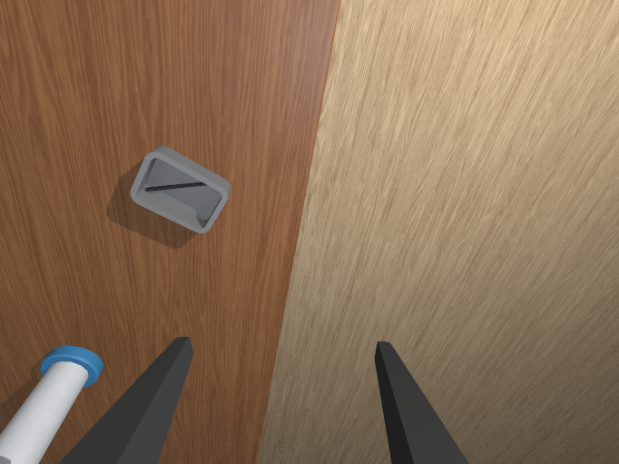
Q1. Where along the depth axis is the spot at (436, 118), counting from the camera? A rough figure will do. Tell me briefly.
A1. I'd say 118 cm.

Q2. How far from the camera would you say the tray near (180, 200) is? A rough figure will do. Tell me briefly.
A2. Approximately 39 cm.

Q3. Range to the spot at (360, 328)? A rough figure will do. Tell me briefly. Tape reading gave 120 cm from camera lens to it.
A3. You said it's 120 cm.

